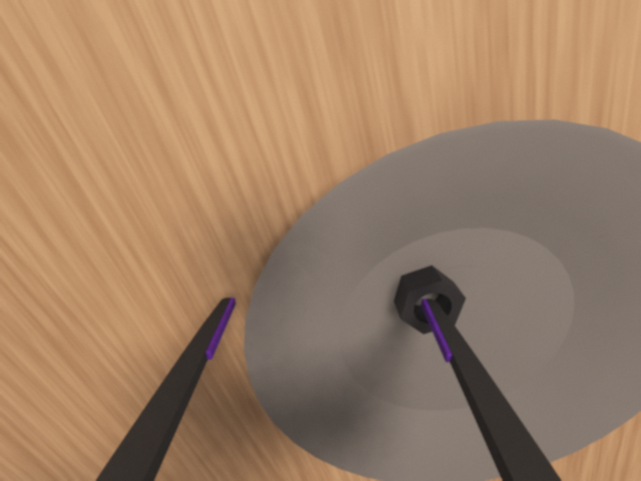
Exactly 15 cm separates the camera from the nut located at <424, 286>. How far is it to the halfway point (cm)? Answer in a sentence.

That comes to 7.5 centimeters.

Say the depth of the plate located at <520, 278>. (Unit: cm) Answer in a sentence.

The depth is 16.7 centimeters.

